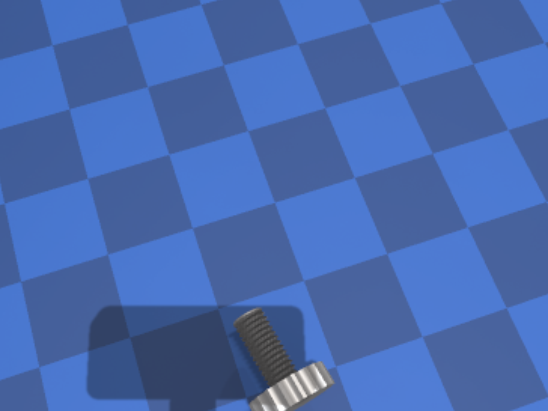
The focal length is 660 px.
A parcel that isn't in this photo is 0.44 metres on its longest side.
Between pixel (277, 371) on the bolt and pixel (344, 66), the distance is 0.137 metres.
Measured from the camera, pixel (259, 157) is 0.269 metres away.
